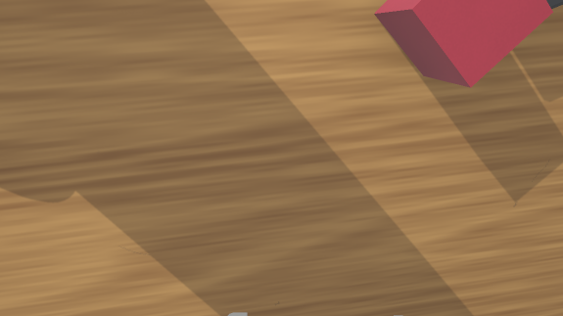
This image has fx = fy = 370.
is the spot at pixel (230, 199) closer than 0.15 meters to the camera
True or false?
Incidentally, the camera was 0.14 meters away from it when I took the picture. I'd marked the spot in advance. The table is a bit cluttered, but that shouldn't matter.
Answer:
True.
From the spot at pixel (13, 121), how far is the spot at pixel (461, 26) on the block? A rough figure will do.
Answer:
About 0.14 meters.
